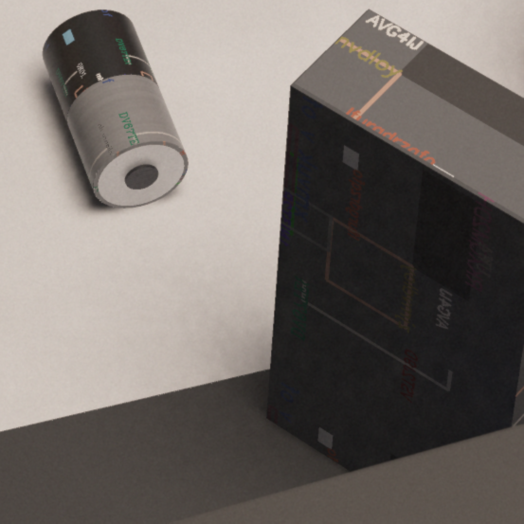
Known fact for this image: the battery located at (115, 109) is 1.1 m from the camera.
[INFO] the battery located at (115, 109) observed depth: 1.1 m
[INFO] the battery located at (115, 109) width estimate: 0.03 m
